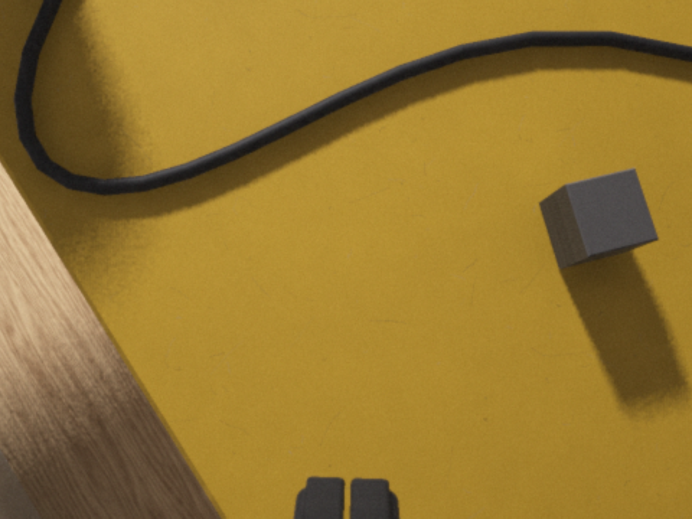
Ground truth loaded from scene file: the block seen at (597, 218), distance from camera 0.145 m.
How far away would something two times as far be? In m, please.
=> 0.29 m
